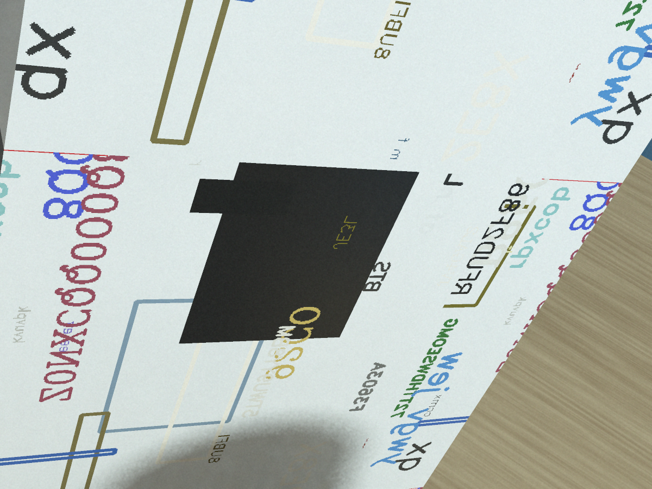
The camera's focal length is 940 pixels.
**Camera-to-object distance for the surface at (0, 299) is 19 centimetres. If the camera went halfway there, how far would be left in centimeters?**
9.5 centimetres.

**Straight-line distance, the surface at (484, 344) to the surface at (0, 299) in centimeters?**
13.3 centimetres.

